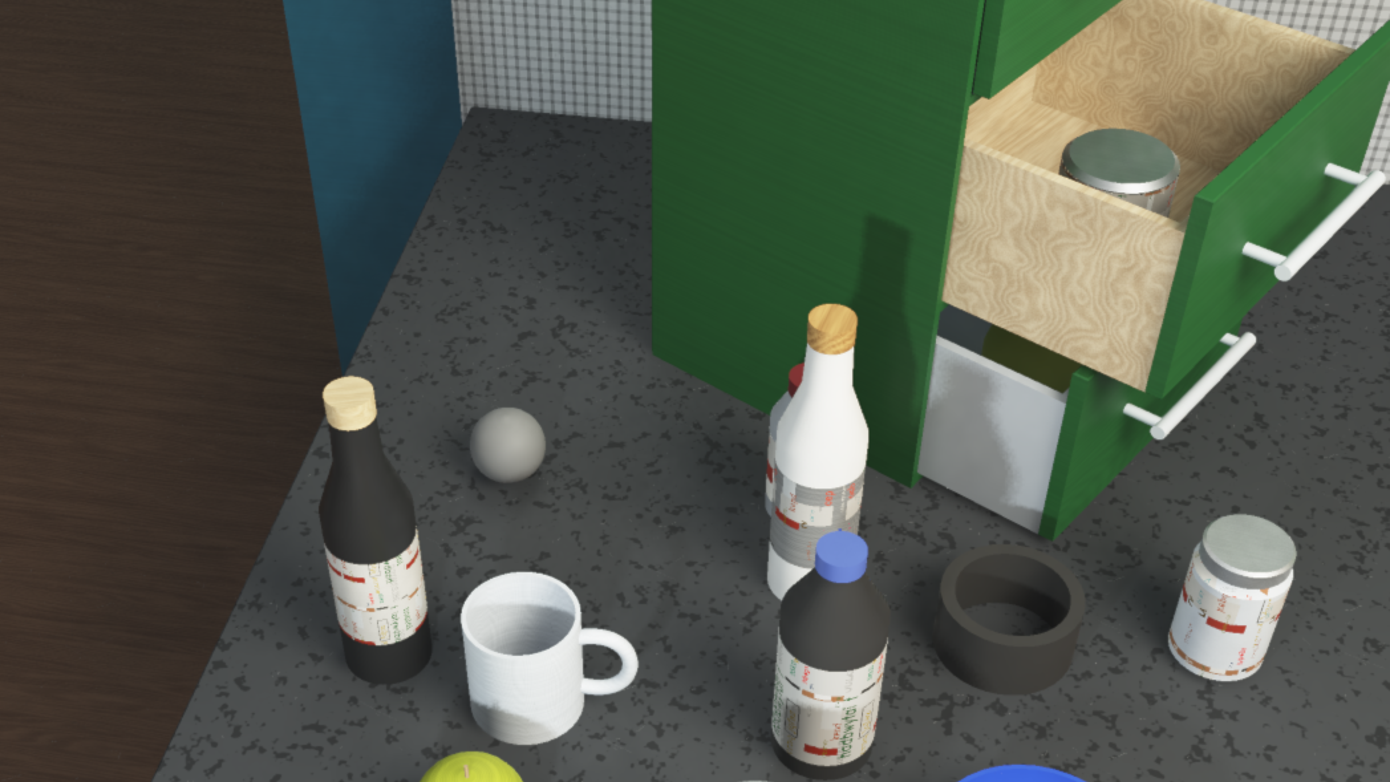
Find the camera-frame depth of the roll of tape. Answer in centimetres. About 121.2 centimeters from the camera.
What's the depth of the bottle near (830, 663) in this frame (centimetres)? Depth: 104 centimeters.
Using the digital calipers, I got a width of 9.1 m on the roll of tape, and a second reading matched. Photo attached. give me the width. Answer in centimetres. That 9.1 m doesn't fit this picture. I'd estimate 9.1 centimeters.
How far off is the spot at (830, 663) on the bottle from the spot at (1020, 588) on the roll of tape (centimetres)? Approximately 23.4 centimeters.
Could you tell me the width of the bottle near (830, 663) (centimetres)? I'd say 6.3 centimeters.
